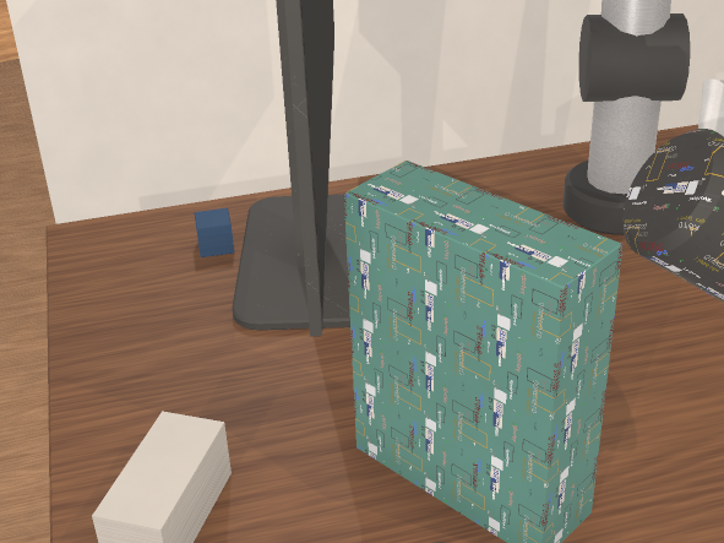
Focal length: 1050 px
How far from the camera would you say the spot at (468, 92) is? about 1360 mm
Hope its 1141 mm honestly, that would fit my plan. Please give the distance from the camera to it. about 1360 mm
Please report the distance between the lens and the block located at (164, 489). about 669 mm
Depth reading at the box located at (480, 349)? about 621 mm
